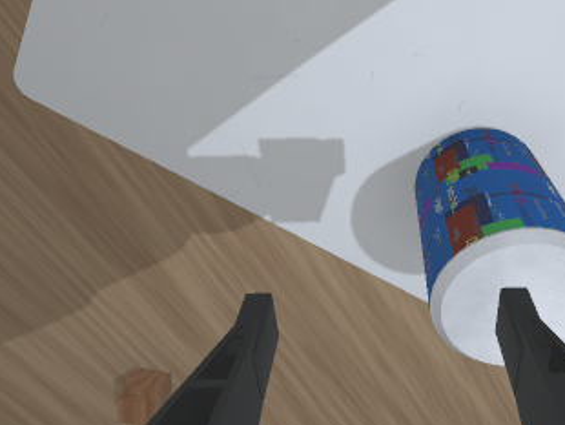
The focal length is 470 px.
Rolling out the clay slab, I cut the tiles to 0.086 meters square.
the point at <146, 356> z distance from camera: 0.401 meters.
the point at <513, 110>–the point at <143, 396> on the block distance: 0.334 meters.
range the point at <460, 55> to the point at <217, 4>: 0.128 meters.
